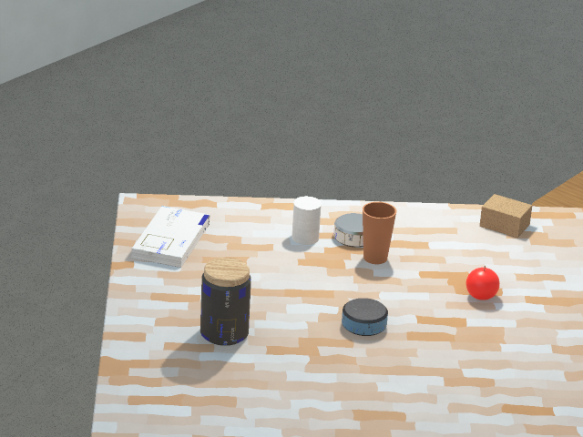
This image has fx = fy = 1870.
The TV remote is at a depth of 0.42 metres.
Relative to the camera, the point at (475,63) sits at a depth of 6.81 metres.
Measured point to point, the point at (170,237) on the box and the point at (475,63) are 3.29 metres apart.
